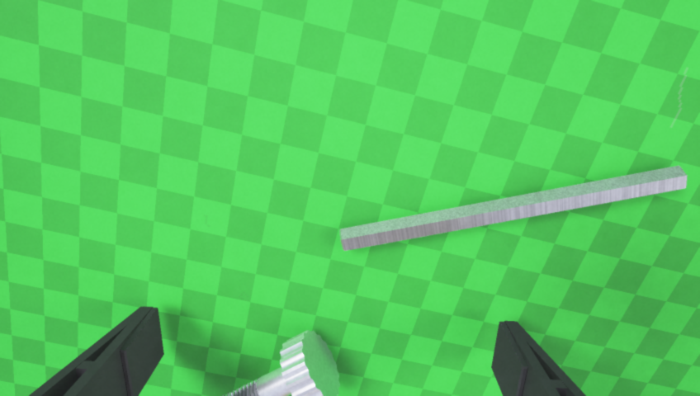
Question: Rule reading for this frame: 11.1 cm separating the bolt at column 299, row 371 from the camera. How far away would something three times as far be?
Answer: That would be 33.3 cm.

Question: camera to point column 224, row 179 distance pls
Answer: 10.9 cm from the camera.

